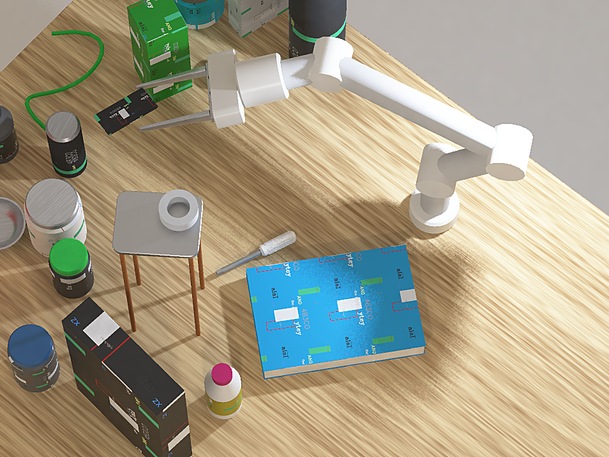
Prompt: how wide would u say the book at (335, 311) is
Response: about 0.17 meters

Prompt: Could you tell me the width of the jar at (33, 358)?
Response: about 0.07 meters

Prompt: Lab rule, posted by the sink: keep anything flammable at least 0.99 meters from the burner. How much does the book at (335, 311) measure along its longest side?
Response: about 0.24 meters

